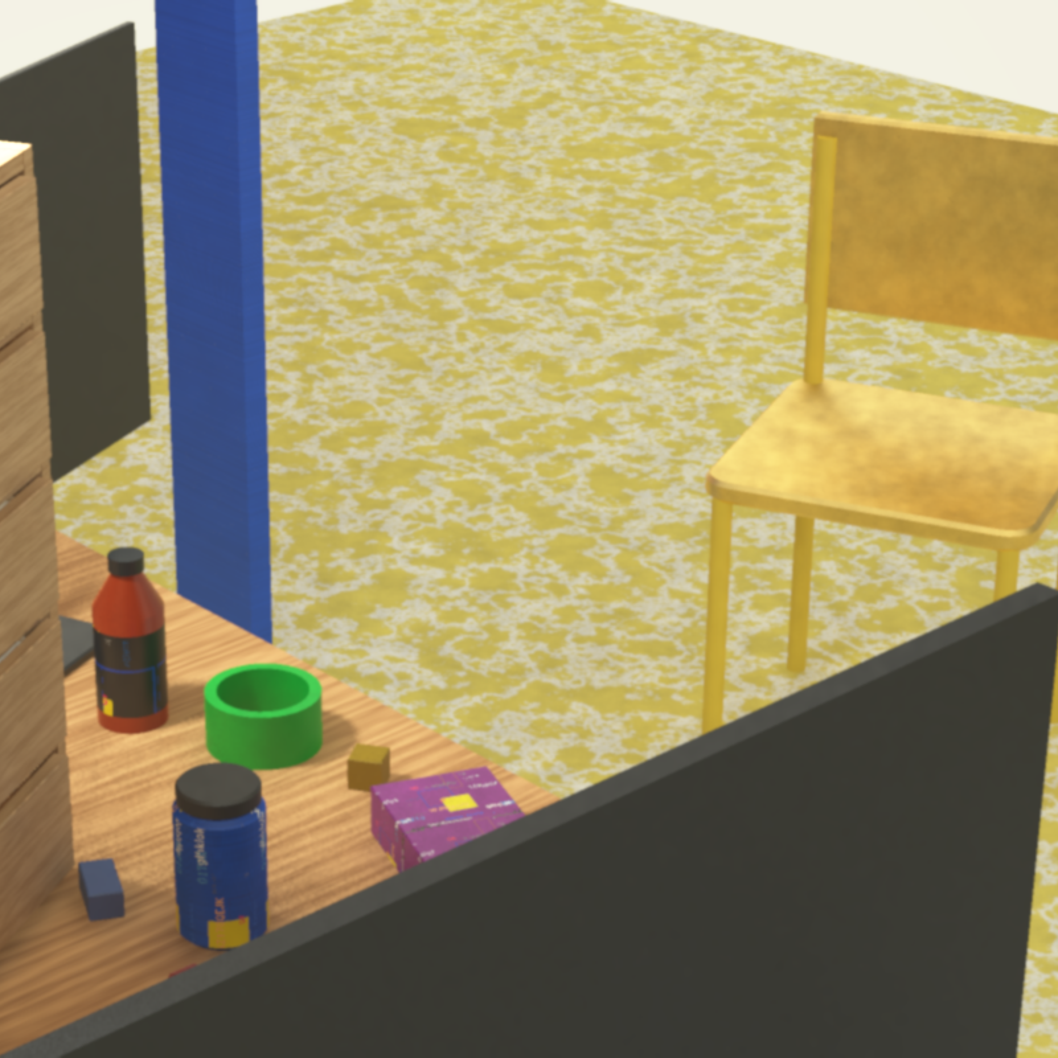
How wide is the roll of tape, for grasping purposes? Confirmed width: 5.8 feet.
I think there's been a mix-up: it looks like 0.3 feet, not 5.8 feet.

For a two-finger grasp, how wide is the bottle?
0.2 feet

